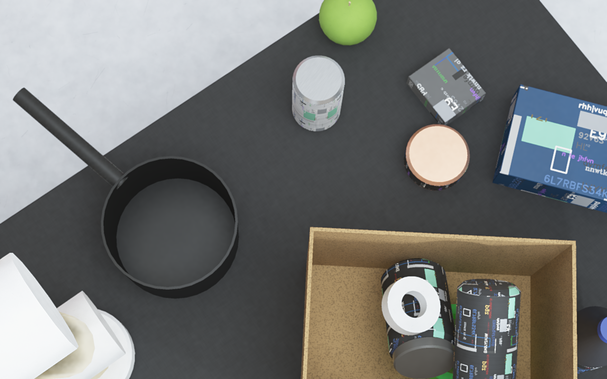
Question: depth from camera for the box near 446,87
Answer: 1.47 m

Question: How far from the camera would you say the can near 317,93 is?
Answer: 1.37 m

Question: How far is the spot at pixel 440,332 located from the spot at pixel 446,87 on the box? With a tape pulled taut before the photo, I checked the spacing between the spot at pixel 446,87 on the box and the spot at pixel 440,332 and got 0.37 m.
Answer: 0.37 m

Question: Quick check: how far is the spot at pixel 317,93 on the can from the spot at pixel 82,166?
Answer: 0.86 m

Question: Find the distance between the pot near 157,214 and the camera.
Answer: 1.47 m

